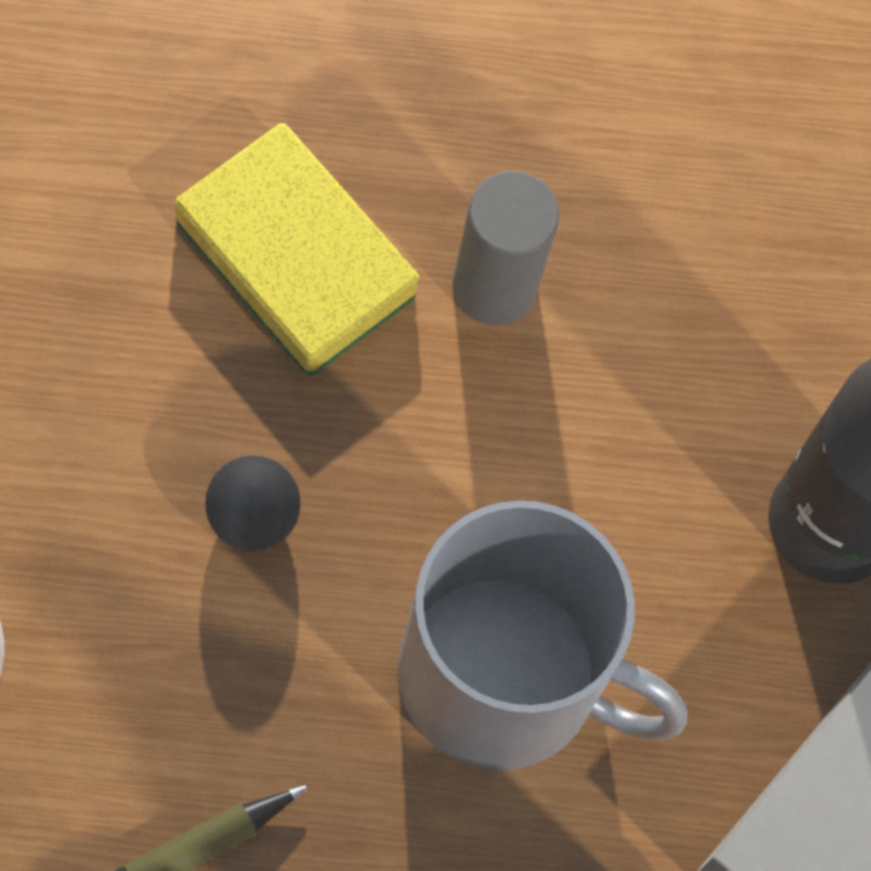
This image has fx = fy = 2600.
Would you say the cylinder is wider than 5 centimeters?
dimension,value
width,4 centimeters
No
